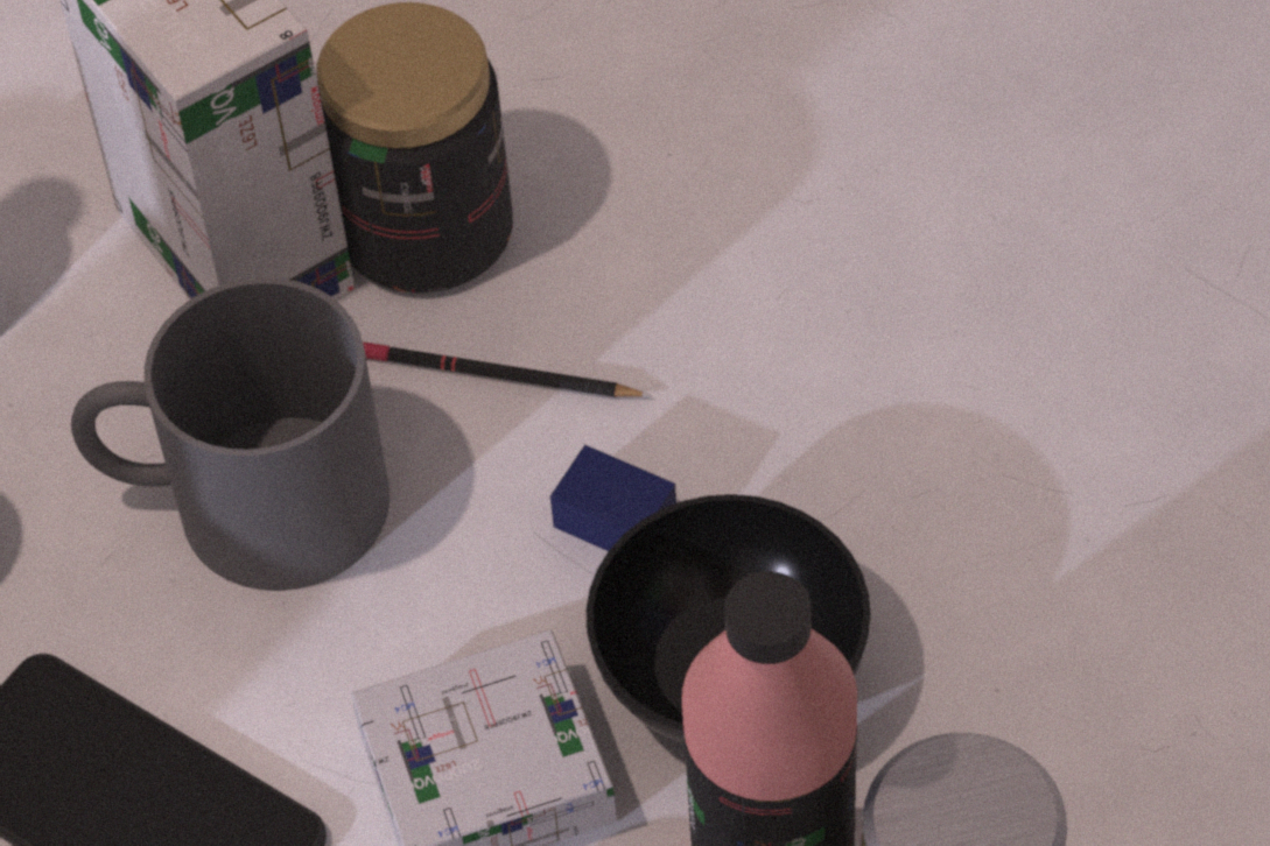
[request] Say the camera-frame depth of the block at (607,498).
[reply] ~1.4 meters
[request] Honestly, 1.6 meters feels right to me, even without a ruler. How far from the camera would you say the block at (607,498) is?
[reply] ~1.4 meters
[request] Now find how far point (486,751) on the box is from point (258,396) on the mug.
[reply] ~0.21 meters
